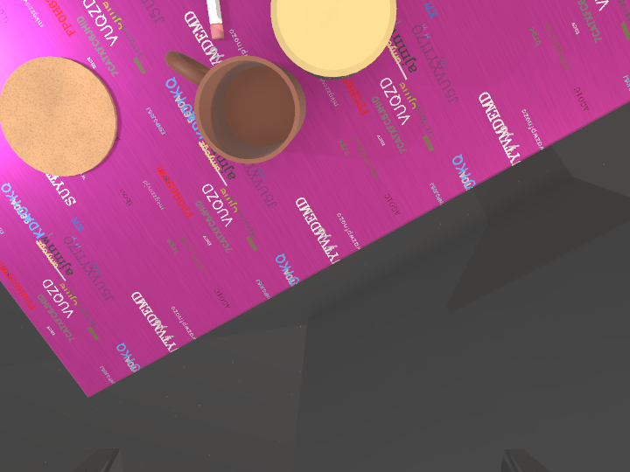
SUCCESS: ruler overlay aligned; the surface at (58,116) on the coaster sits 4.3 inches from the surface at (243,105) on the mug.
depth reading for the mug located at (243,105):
12.7 inches
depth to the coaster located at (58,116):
12.9 inches
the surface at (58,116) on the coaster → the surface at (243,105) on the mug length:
4.3 inches
